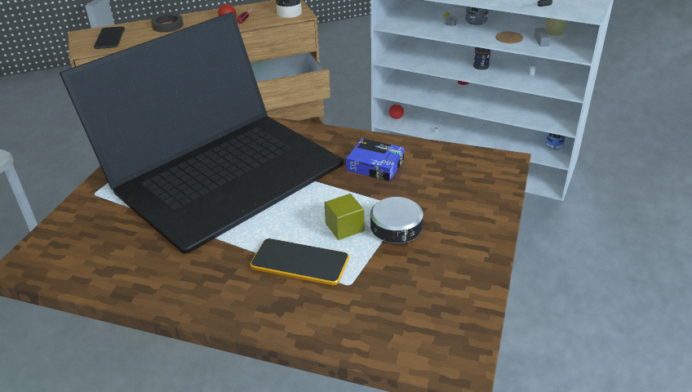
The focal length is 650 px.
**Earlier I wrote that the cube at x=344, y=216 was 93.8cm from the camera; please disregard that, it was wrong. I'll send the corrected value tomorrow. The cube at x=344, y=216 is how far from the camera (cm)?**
103.1cm.

